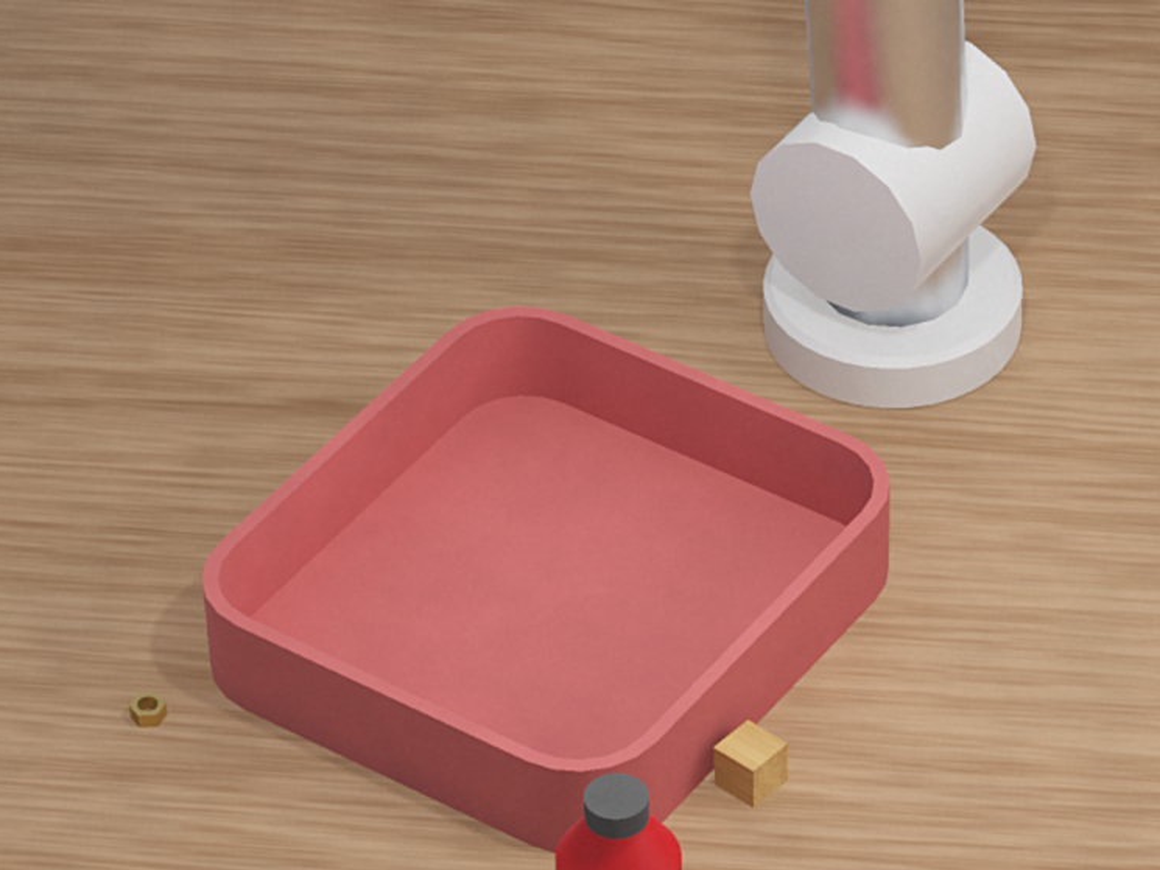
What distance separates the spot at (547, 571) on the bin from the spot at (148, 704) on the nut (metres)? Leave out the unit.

0.22

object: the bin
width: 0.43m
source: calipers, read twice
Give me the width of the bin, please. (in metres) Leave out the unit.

0.43

